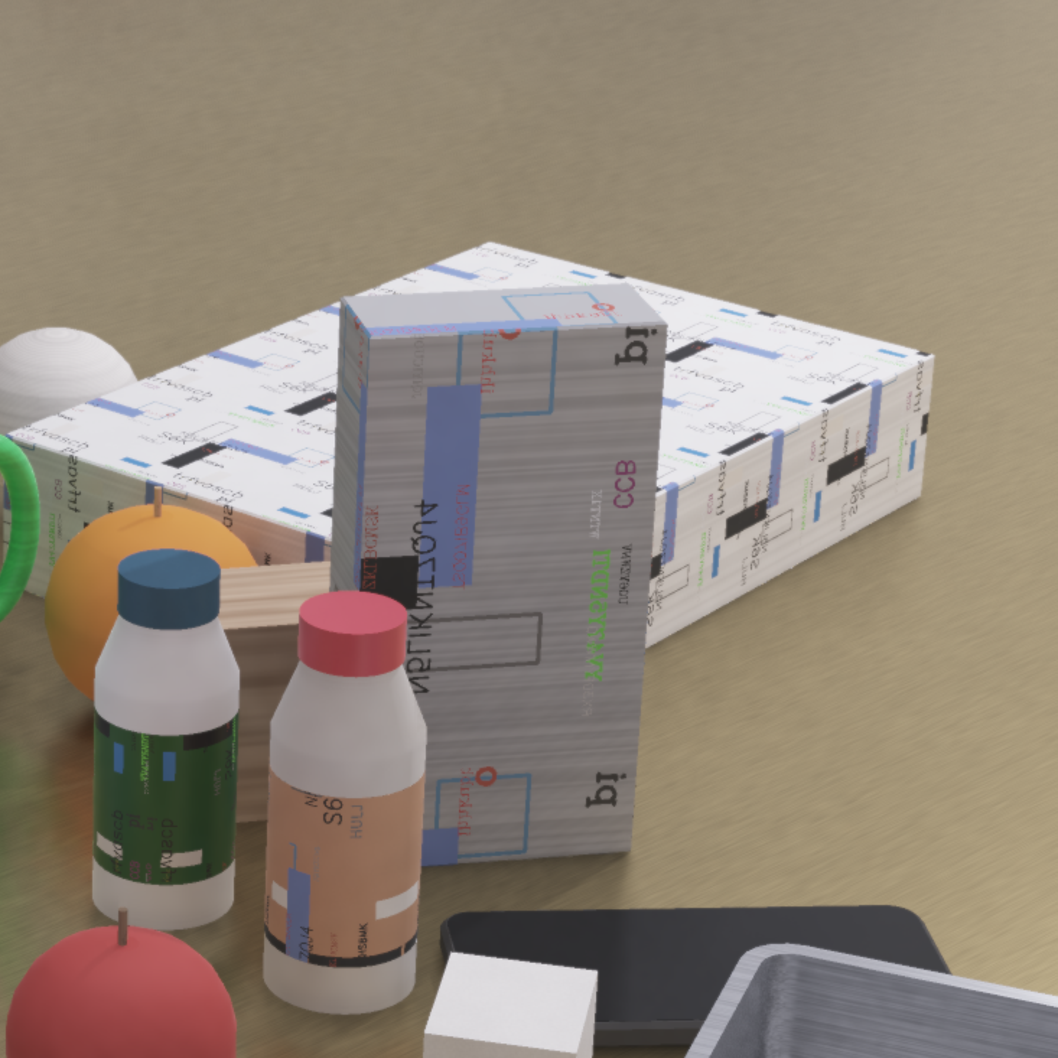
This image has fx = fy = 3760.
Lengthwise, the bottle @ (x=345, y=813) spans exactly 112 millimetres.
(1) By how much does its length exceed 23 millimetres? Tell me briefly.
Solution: That would be 89 millimetres.
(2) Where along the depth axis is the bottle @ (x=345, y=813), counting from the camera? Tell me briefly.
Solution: The camera sees the bottle @ (x=345, y=813) at a depth of 967 millimetres.
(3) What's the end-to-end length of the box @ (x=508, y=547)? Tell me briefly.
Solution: Along its longest axis, the box @ (x=508, y=547) measures 165 millimetres.
